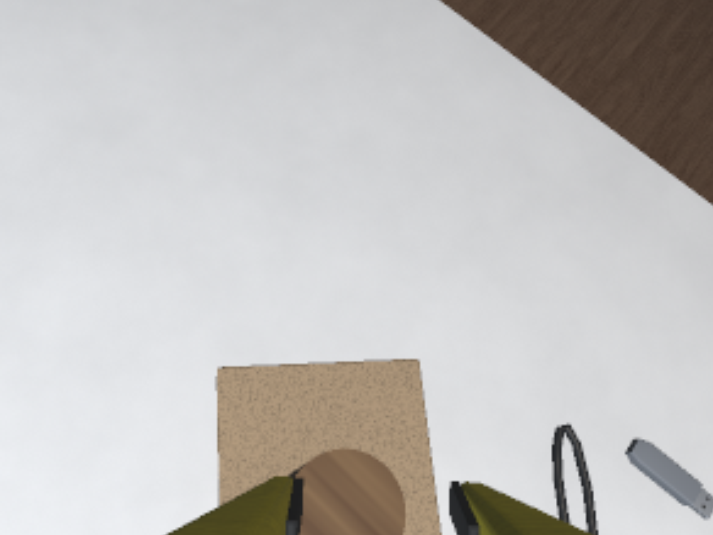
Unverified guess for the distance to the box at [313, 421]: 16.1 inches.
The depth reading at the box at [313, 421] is 12.2 inches.
